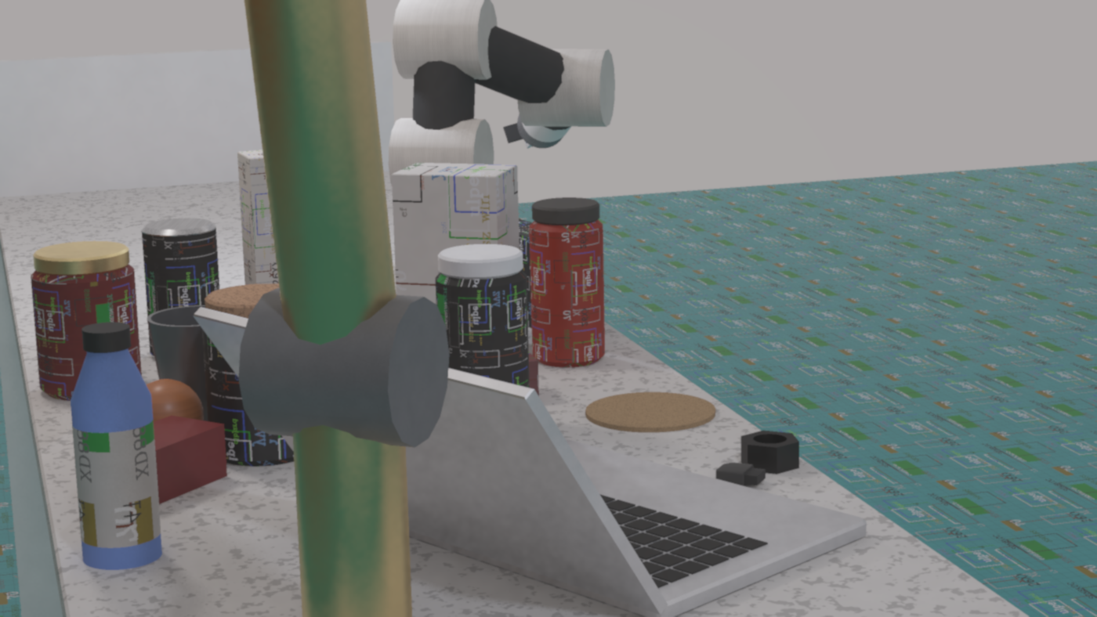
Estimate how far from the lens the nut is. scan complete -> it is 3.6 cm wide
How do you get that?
Actual size ≈ 3.6 cm (your figure)
Endpoints: (741, 452), (798, 452)
Size in the image = 798 - 741 = 57 px
Focal length ≈ 2010 px
Depth = focal length × actual size / size in the image = 2010 × 3.6 / 57 = 126.9 cm
